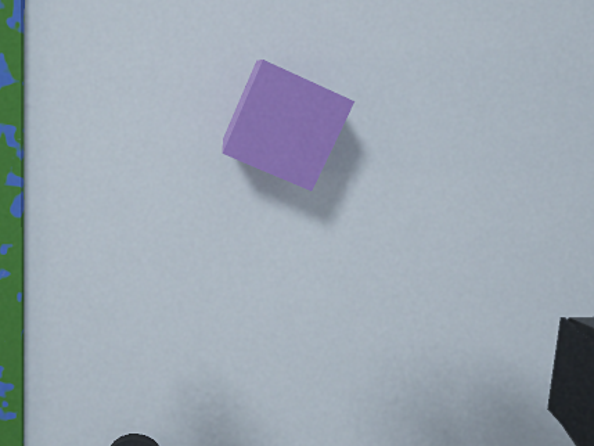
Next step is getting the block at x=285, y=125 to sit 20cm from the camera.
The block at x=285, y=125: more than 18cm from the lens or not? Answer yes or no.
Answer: No.
